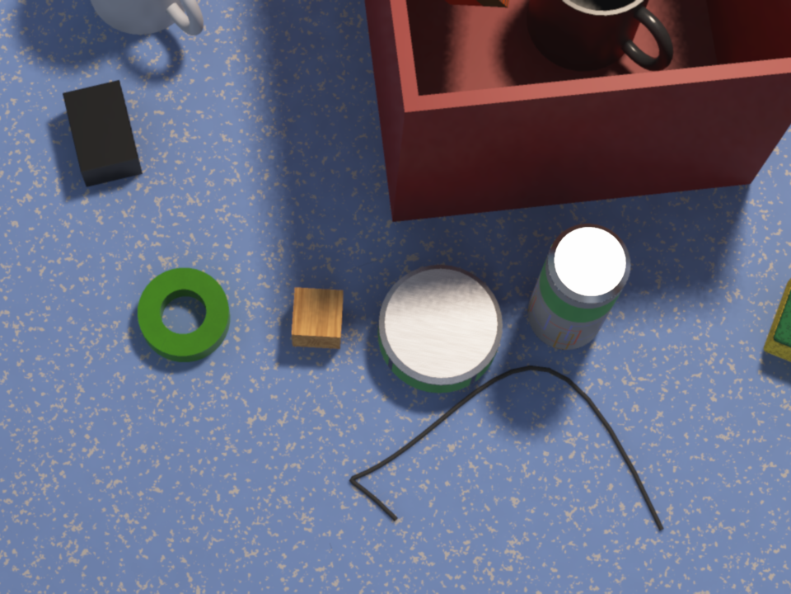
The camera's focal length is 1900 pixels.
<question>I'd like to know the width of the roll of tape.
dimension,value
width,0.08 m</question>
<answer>According to the information above, 0.08 m.</answer>
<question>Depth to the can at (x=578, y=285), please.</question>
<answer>It's 1.53 m away.</answer>
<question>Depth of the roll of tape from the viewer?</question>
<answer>That's 1.67 m.</answer>
